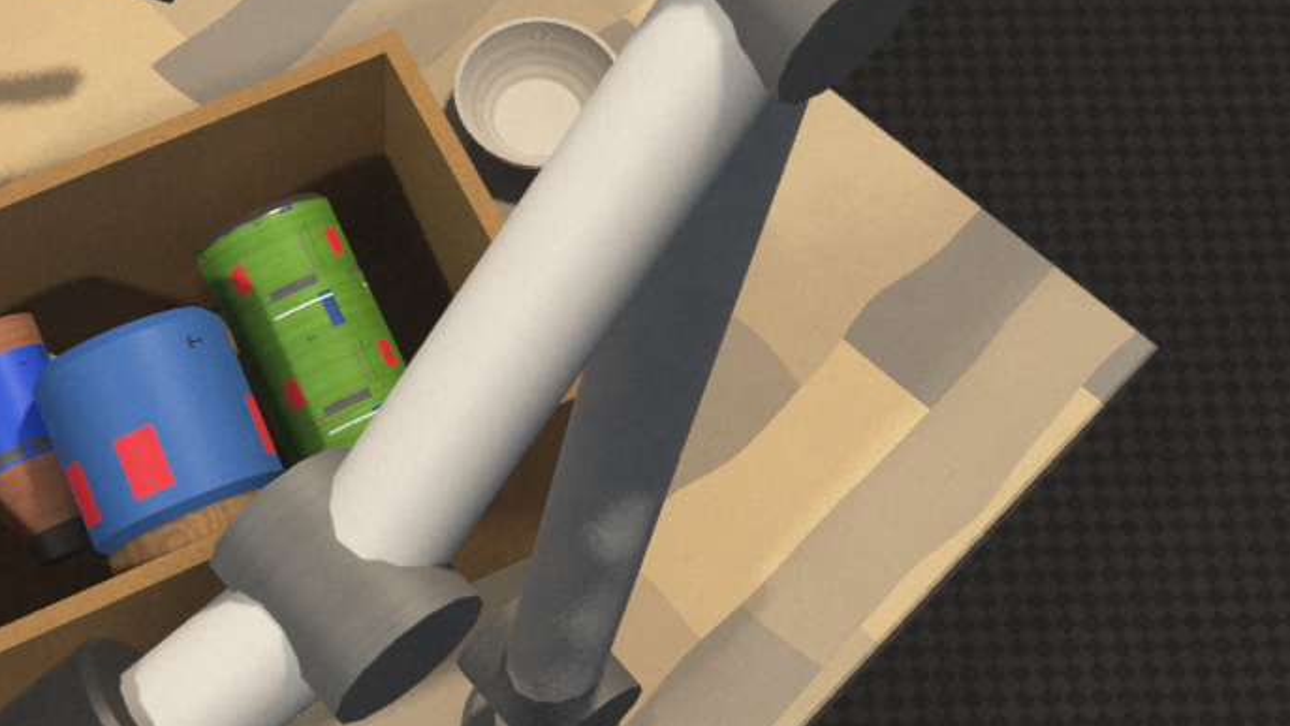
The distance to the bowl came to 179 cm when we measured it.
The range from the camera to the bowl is 179 cm.
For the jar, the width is 11 cm.
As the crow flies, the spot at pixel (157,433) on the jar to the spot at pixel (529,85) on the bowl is 45 cm.
